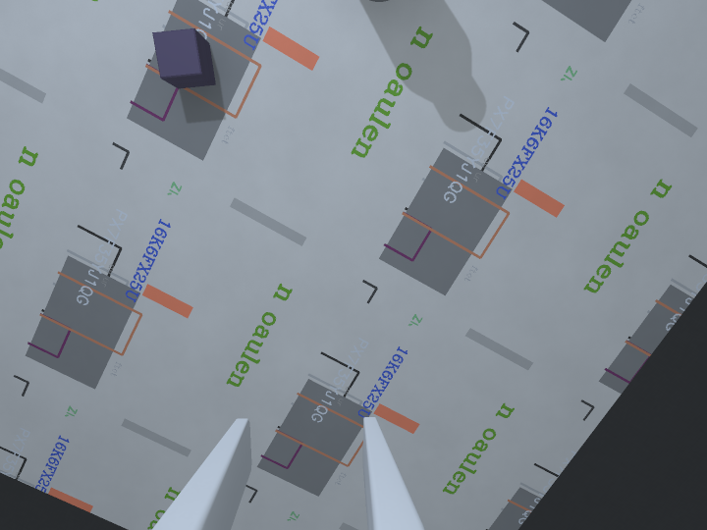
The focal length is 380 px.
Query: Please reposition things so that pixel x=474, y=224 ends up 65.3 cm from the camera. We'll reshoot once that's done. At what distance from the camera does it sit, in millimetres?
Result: Seen from the camera, pixel x=474, y=224 lies at a depth of 338mm.
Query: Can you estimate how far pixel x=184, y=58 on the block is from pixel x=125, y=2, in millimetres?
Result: The straight-line distance between pixel x=184, y=58 on the block and pixel x=125, y=2 is 82mm.
